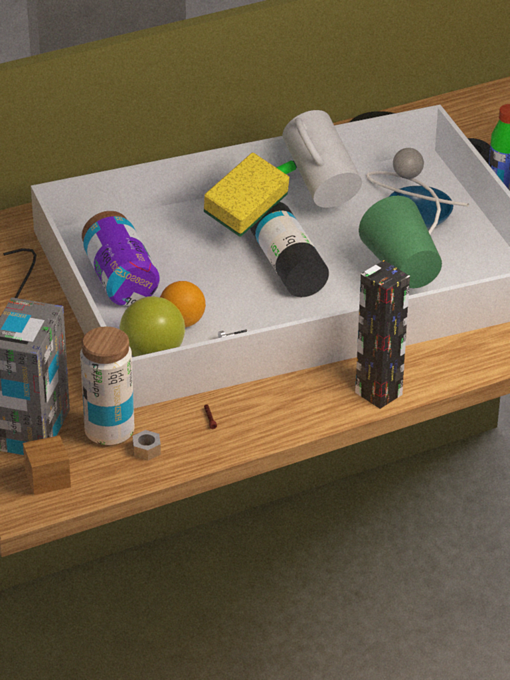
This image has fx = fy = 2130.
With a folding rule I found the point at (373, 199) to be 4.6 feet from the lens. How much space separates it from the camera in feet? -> 4.6 feet
